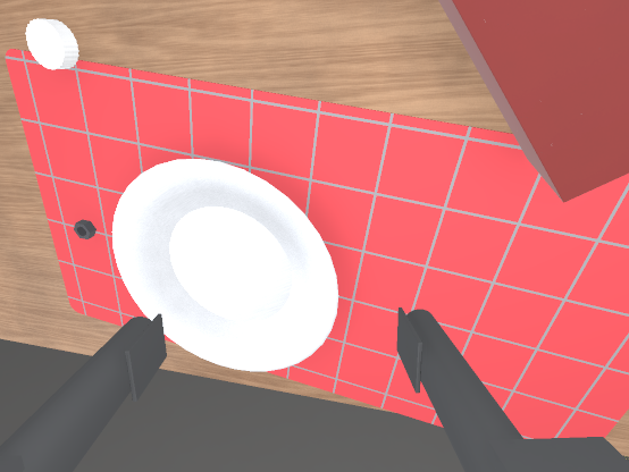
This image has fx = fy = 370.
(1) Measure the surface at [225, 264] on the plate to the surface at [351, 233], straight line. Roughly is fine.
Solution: 0.12 m
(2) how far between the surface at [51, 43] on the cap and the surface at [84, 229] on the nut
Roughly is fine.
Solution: 0.16 m
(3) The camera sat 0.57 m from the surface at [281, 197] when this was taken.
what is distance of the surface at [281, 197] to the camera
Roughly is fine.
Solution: 0.57 m
